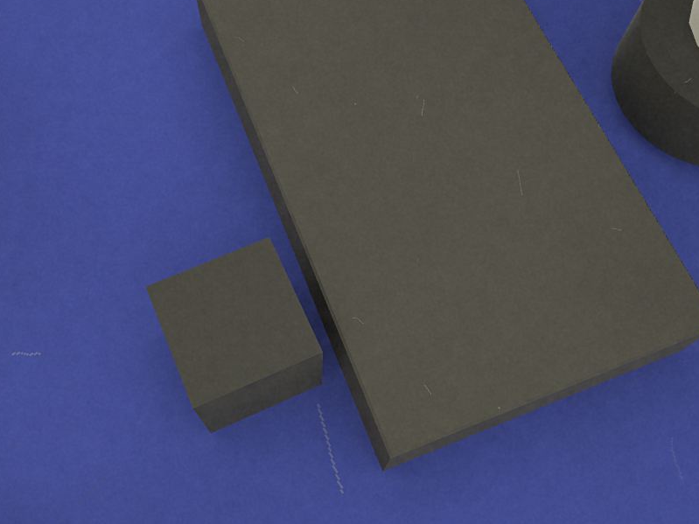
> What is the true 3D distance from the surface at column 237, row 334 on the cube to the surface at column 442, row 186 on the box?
About 0.077 meters.
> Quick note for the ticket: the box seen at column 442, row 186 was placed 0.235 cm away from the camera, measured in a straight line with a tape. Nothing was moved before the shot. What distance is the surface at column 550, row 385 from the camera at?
About 0.213 meters.
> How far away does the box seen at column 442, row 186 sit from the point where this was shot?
0.235 cm can't be right. It looks like about 0.235 meters.
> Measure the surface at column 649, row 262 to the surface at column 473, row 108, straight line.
About 0.071 meters.
